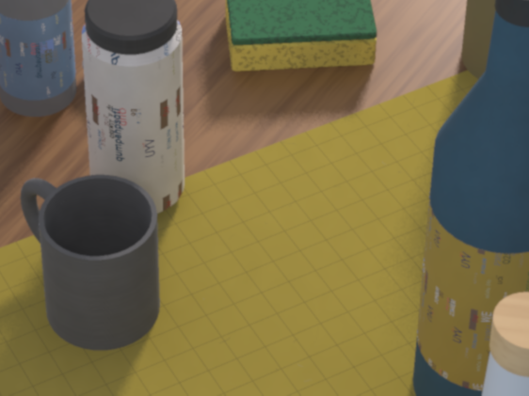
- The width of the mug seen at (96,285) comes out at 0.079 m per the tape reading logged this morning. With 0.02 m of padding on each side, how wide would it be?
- 0.119 m
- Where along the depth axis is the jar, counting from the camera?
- 1.413 m
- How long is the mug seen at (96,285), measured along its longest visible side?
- 0.122 m
